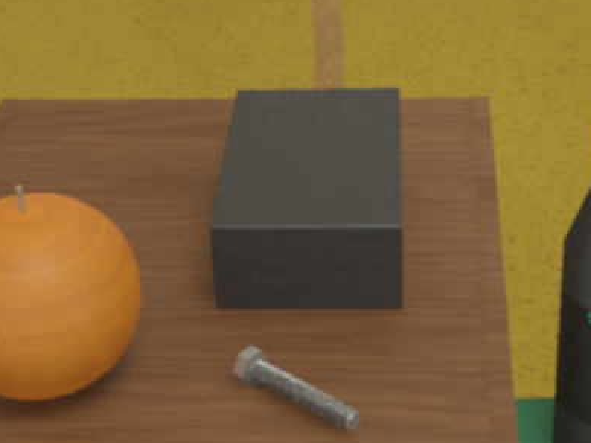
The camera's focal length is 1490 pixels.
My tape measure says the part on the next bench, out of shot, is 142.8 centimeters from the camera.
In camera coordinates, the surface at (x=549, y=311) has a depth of 227.9 centimeters.
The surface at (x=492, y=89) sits 293.4 centimeters from the camera.
